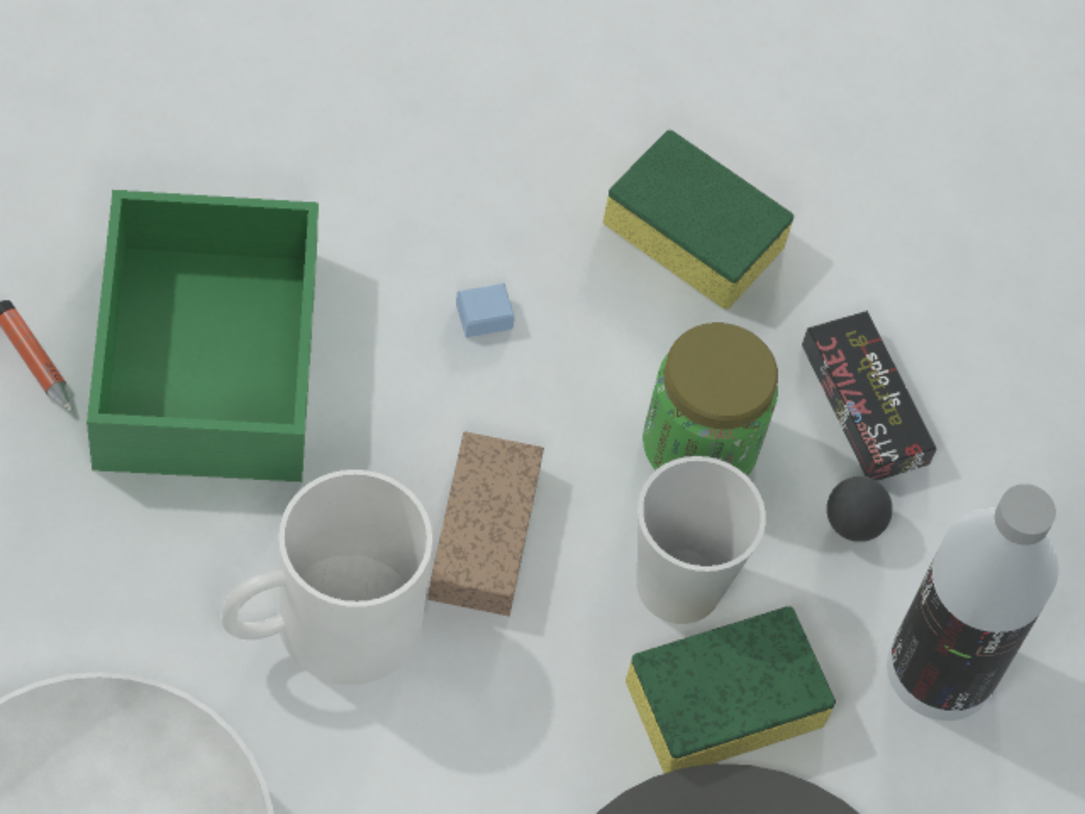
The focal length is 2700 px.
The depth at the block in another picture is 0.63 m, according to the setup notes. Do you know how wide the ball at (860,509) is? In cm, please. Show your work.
Distance from the camera ≈ 161.8 cm
Opposite edges: (828, 509), (890, 509)
Span in pixels = 890 − 828 = 62 px
Actual span = distance from the camera × span in pixels / focal length = 161.8 × 62 / 2700 = 3.7 cm
